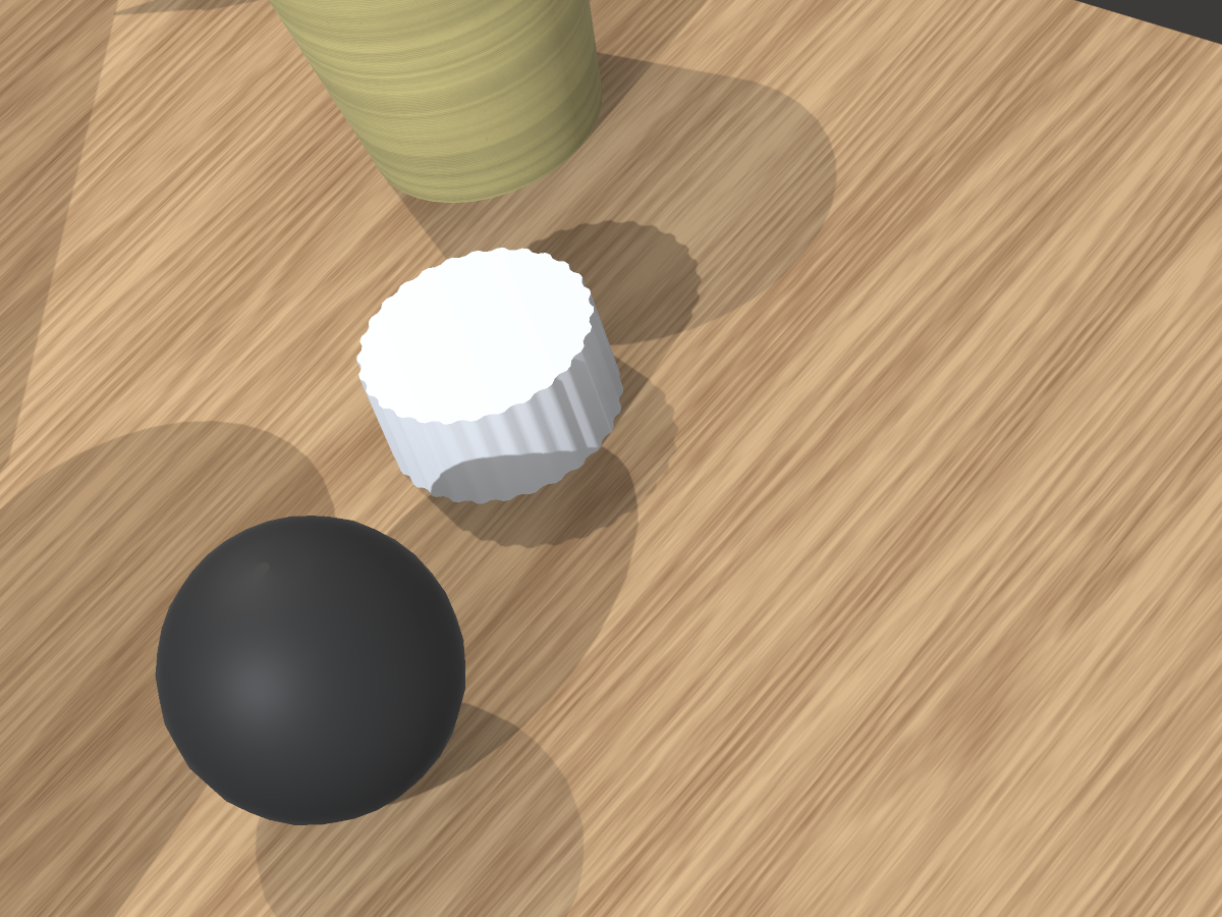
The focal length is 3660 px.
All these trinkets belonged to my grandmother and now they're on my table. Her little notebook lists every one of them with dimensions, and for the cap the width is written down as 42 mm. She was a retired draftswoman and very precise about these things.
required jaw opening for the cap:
42 mm.
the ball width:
48 mm.
